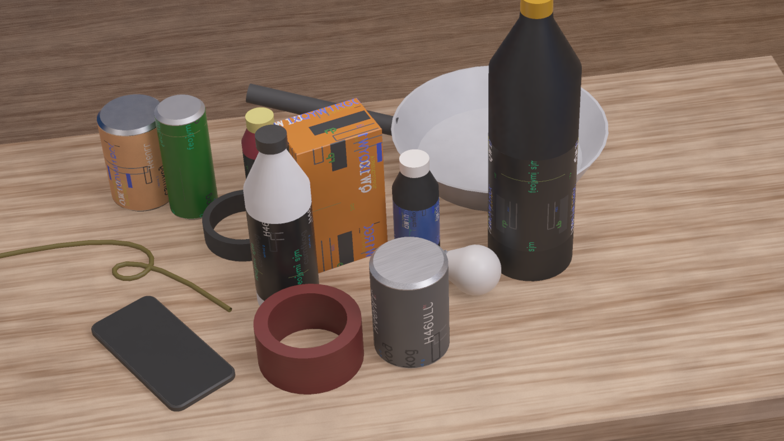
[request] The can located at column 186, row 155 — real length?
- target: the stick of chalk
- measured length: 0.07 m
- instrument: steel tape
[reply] It's about 0.14 m long.
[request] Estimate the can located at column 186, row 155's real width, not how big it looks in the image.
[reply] The can located at column 186, row 155: about 0.05 m.
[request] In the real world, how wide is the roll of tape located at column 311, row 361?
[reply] roughly 0.1 m
